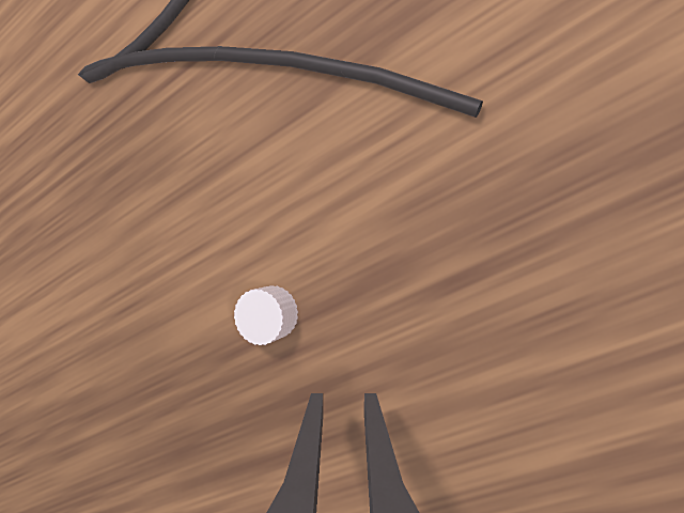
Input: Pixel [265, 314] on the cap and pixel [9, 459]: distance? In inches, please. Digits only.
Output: 7.6
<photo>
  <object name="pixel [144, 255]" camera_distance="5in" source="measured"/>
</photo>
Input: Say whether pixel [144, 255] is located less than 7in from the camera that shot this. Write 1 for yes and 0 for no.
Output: 1
